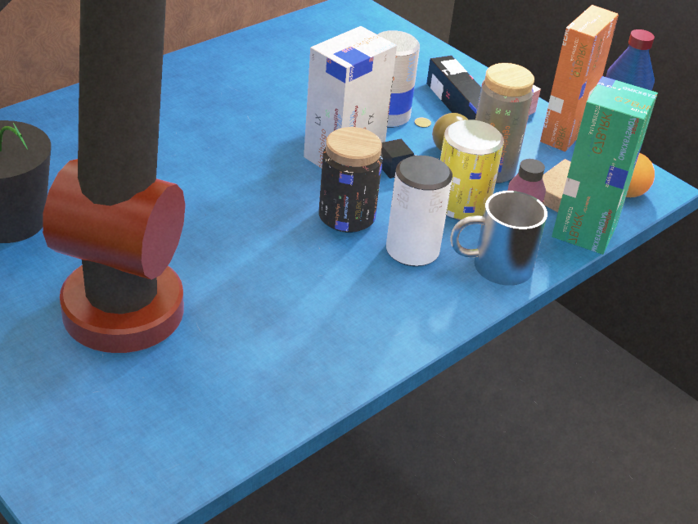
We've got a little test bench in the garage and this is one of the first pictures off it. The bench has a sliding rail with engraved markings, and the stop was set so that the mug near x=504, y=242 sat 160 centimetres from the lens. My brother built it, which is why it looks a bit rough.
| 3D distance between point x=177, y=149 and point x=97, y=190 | 52 centimetres |
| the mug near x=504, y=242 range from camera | 160 centimetres |
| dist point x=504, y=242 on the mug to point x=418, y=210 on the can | 14 centimetres |
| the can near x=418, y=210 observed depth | 159 centimetres |
